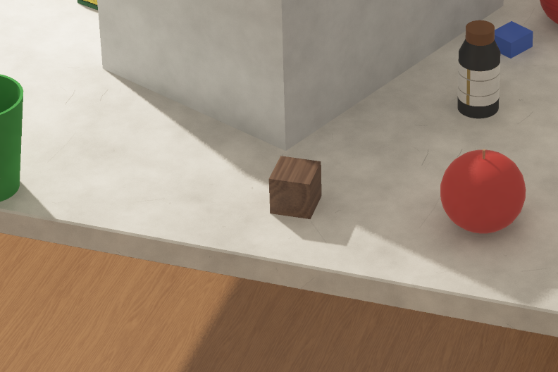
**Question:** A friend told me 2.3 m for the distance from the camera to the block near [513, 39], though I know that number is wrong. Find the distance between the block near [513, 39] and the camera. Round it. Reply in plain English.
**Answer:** The distance between the lens and the block near [513, 39] is 2.4 m.

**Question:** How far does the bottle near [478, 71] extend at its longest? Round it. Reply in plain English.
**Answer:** The span of the bottle near [478, 71] along its longest direction is 0.1 m.

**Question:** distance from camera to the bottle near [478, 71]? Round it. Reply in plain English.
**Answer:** The range from the camera to the bottle near [478, 71] is 2.3 m.

